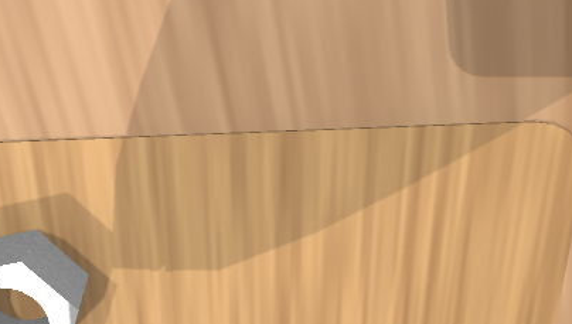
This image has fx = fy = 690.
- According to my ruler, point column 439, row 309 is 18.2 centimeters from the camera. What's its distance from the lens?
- 18.2 centimeters, going by the figure you gave.
